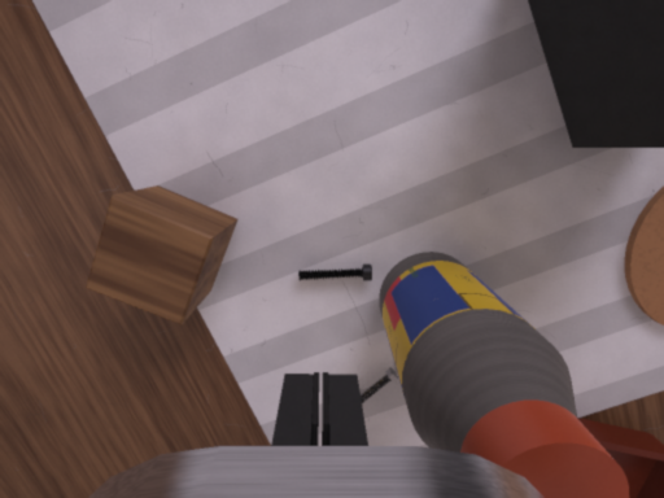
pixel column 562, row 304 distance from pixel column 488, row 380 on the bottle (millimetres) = 117
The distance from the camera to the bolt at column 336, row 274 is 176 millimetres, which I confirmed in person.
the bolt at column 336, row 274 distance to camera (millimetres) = 176
